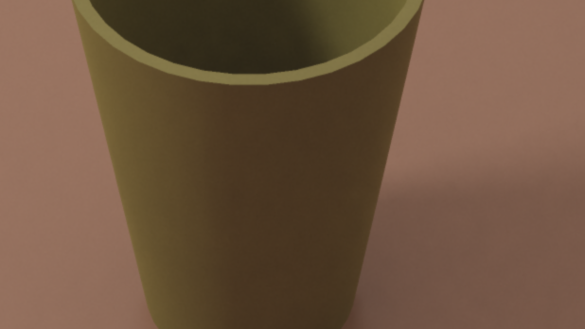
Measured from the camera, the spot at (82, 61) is 50.2 cm away.
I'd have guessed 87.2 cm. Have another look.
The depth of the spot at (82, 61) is 50.2 cm.
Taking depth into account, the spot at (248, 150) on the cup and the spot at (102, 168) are 12.3 cm apart.
